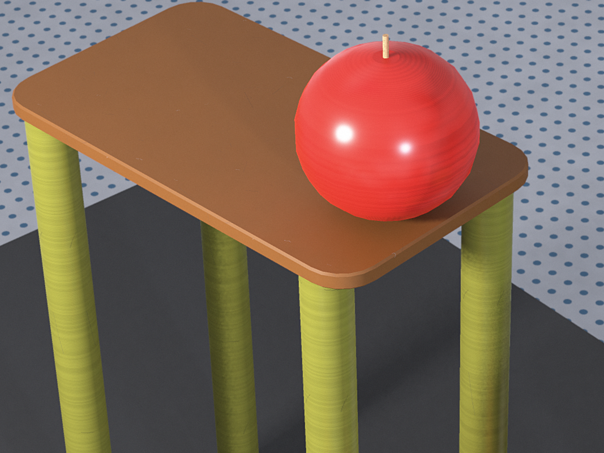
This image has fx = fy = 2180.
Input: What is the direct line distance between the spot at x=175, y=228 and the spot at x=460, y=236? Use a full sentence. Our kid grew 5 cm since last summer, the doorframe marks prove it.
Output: Measured point to point, the spot at x=175, y=228 and the spot at x=460, y=236 are 120 cm apart.
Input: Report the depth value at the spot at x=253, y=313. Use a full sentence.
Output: The camera is separated from the spot at x=253, y=313 by 138 cm.
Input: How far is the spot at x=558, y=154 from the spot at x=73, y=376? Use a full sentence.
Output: A string stretched from the spot at x=558, y=154 to the spot at x=73, y=376 would measure 174 cm.
